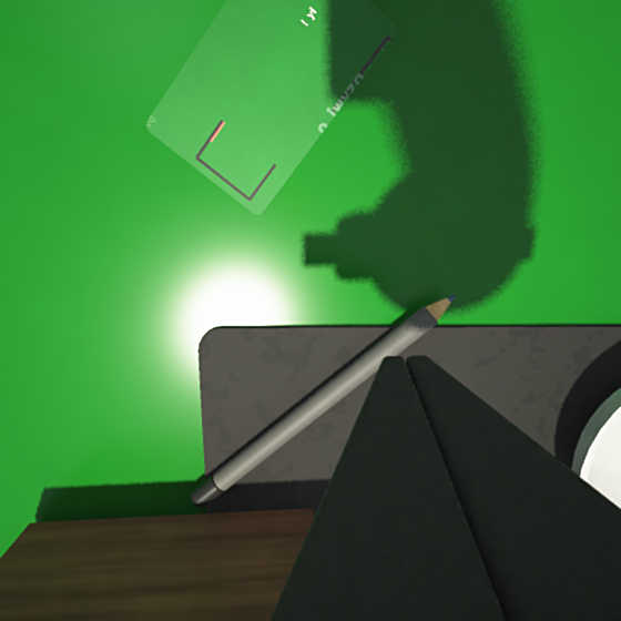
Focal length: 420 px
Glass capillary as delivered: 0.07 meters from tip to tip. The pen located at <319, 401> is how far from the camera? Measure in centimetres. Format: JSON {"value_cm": 17.4}
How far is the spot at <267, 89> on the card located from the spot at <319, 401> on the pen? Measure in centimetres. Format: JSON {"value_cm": 12.4}
